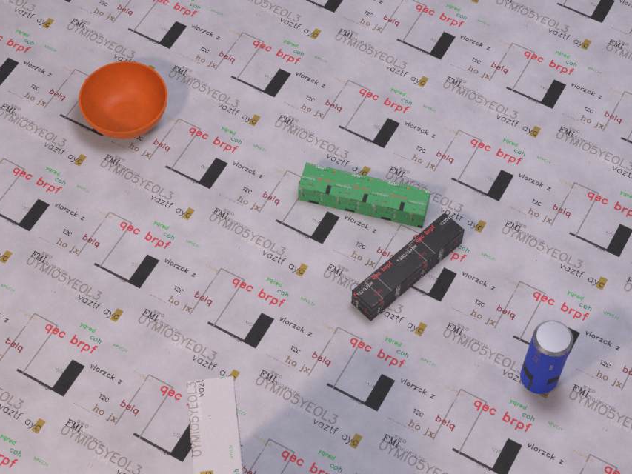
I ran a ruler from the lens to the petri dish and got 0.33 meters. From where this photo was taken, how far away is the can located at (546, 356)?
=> 1.81 meters
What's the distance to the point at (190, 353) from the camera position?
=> 1.95 meters
